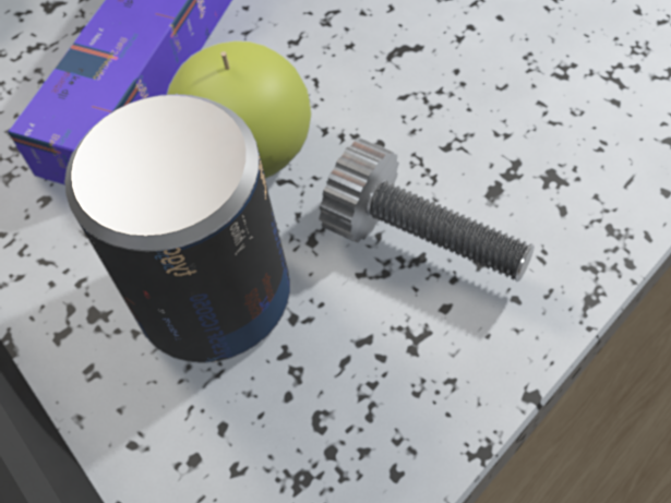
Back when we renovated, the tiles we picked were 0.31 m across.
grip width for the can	0.072 m
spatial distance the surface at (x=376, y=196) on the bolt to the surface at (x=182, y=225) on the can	0.121 m
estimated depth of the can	0.344 m
